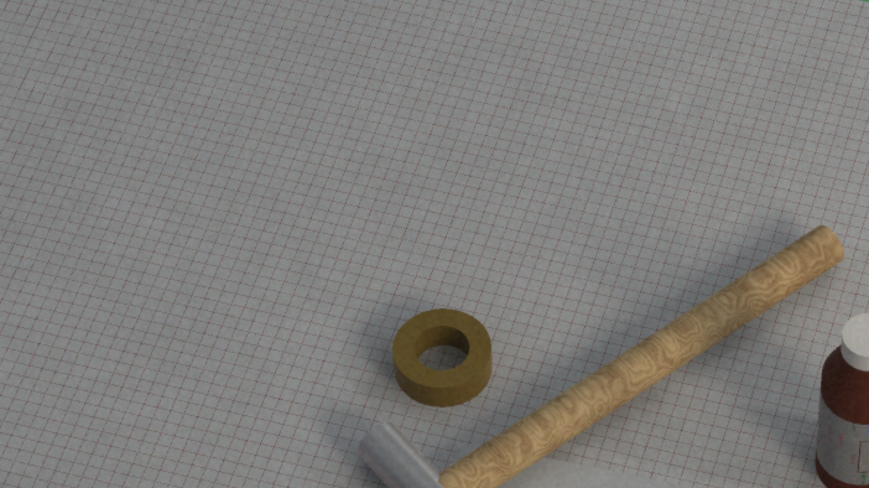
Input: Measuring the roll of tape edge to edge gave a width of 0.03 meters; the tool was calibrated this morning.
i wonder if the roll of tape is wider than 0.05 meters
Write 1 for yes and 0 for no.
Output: 0
